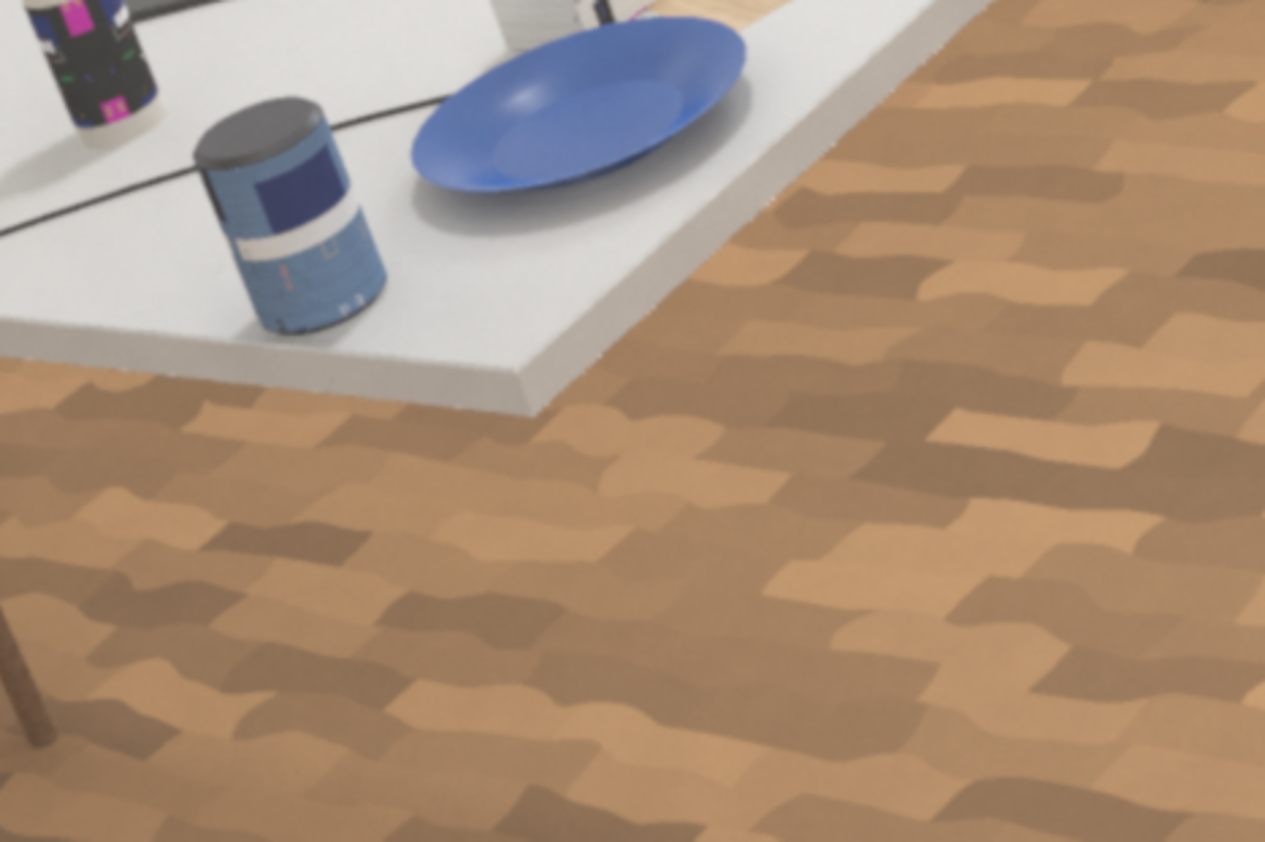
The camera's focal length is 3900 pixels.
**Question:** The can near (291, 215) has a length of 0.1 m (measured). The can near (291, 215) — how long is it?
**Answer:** 0.1 m

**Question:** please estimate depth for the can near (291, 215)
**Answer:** 1.63 m

